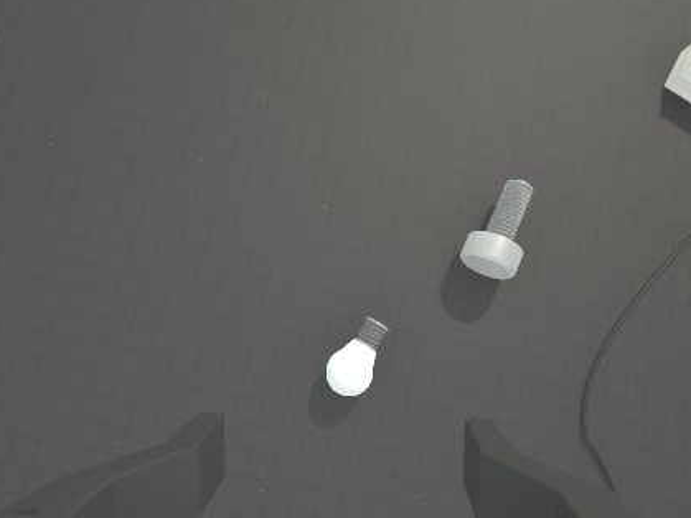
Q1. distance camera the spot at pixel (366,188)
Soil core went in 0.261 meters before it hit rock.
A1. 0.3 meters

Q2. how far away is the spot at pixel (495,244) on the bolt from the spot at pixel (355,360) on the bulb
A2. 0.115 meters

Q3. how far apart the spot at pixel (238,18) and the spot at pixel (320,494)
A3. 0.344 meters

